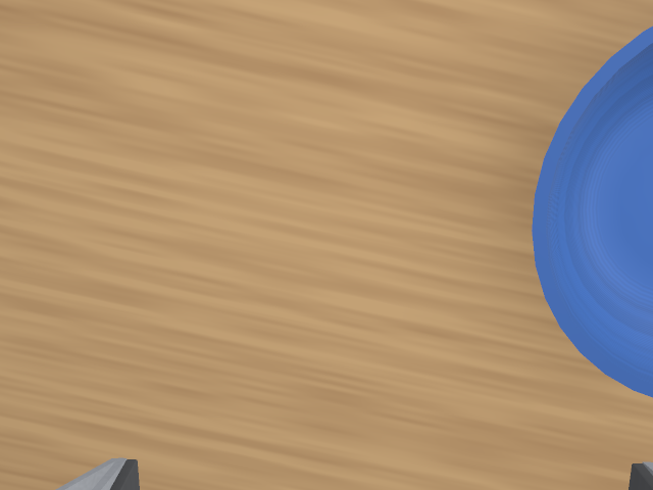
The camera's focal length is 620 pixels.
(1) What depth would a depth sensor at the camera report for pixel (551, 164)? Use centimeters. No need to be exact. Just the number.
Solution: 13
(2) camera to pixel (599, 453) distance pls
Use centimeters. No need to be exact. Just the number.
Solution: 17
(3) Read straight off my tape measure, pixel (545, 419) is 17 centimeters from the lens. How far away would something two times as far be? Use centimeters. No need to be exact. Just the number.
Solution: 34
